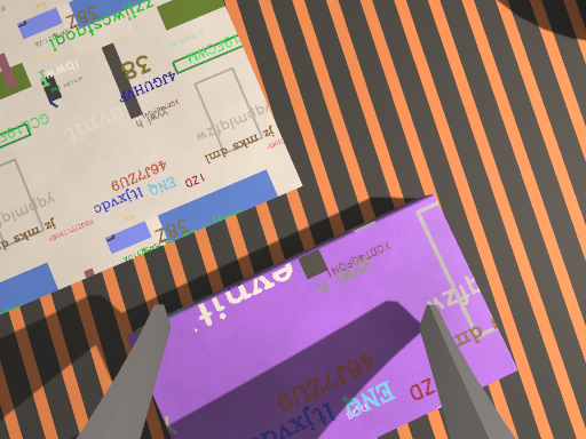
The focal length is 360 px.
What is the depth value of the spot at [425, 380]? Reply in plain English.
15.4 cm or so.

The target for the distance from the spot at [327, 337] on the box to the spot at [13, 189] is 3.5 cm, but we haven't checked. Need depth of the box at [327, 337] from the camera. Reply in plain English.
15.4 cm or so.

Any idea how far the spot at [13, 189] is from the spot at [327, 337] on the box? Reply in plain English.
Close to 16.8 cm.

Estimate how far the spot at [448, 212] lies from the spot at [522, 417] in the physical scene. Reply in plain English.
Approximately 10.6 cm.

